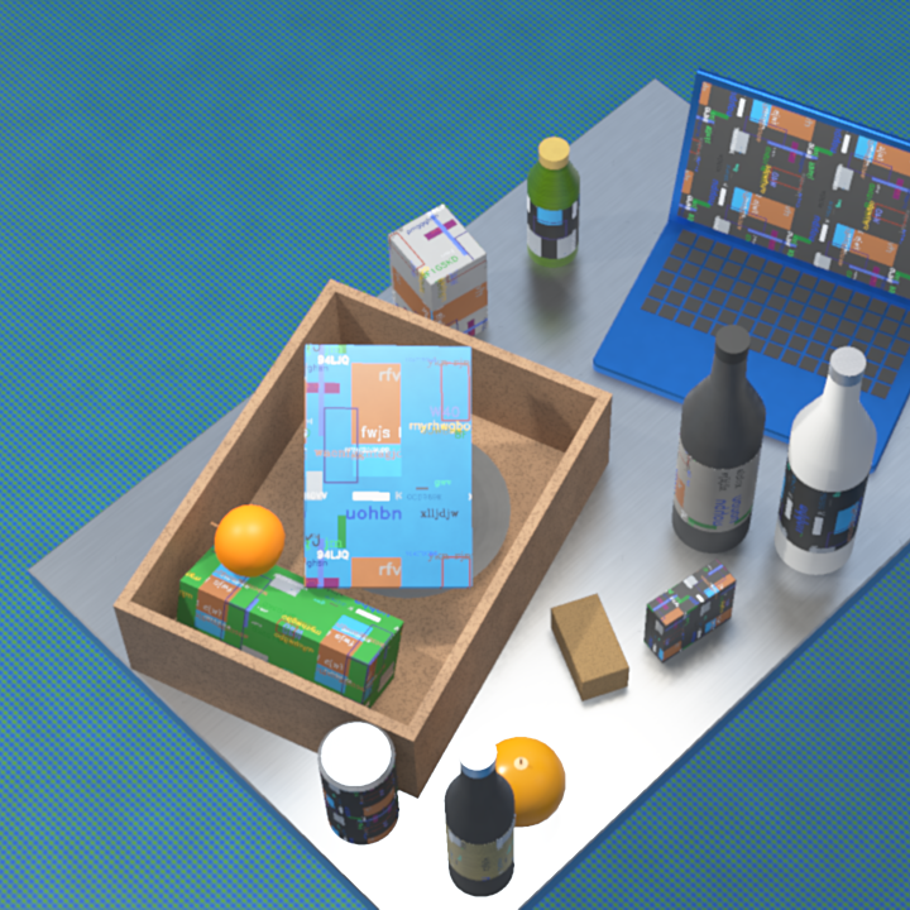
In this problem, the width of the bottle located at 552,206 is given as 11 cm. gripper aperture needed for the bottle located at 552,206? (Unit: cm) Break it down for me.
Real span = 11.0 cm (as stated)
No estimate is needed, so the answer is 11.0 cm.
